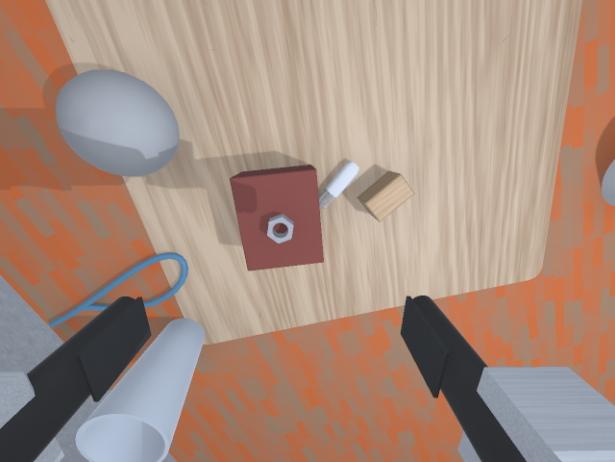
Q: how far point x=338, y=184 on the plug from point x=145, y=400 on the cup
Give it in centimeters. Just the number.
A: 23.6
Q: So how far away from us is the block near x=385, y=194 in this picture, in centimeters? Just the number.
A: 22
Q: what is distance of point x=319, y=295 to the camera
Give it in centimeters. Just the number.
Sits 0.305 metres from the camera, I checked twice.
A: 30.5
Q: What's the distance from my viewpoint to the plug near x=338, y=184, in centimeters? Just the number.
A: 24.8
